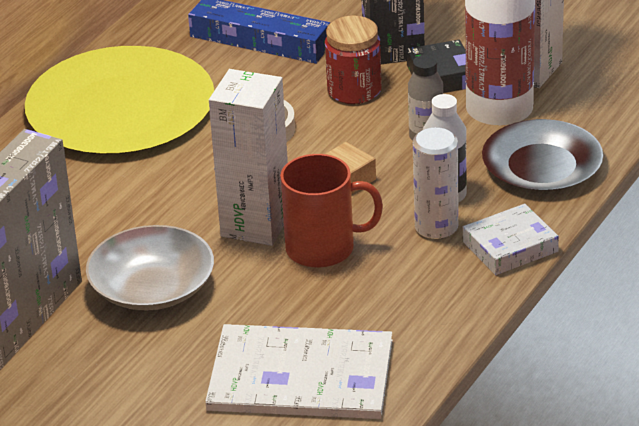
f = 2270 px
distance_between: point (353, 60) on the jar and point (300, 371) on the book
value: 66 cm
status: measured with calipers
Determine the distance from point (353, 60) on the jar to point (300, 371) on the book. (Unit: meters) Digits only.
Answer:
0.66
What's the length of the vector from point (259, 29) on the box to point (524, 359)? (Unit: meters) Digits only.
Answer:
0.96
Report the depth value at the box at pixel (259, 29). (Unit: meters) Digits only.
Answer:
3.71
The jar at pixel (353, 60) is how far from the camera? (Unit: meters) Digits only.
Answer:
3.55
